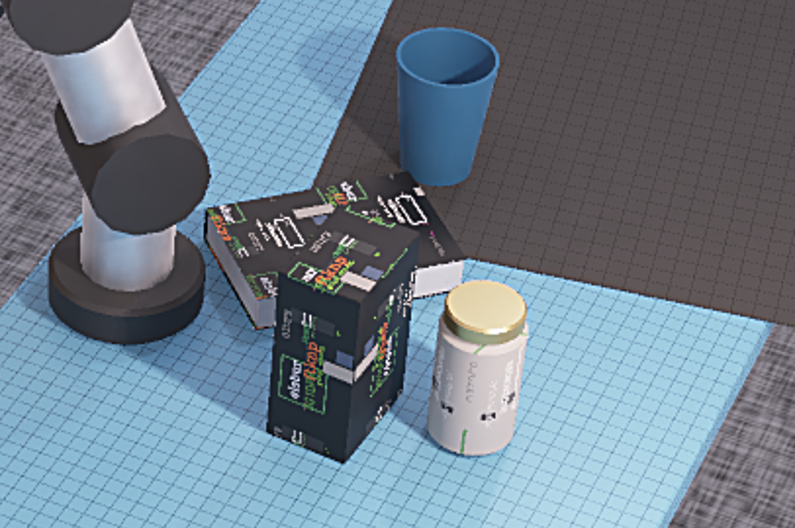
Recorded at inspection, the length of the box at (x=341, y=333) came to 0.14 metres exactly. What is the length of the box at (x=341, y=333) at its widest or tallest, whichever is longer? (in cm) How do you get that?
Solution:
Actual size = 14.0 cm (given)
Answer: 14.0 cm
